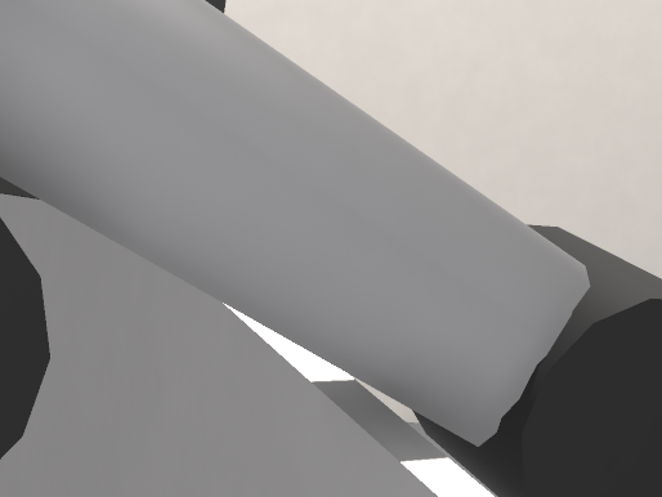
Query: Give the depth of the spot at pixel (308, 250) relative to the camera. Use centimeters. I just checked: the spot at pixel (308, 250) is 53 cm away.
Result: Along the camera's viewing axis, the spot at pixel (308, 250) is 53 cm out.
